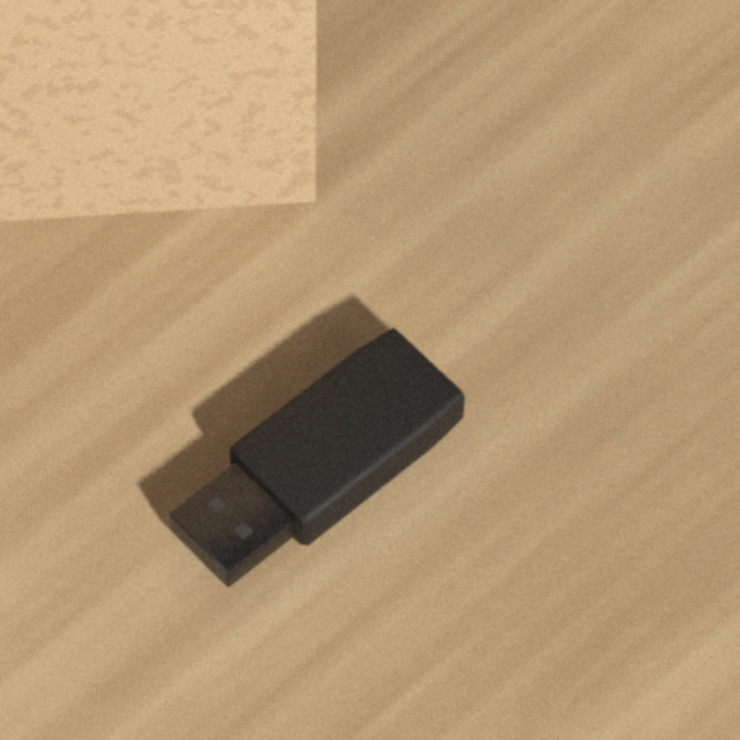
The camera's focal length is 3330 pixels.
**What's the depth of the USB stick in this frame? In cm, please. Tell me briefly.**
I'd say 44.2 centimeters.

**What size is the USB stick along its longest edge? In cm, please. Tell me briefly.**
Approximately 4.2 centimeters.

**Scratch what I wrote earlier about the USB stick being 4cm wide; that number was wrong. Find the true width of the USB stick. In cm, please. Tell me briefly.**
I'd say 1.7 centimeters.

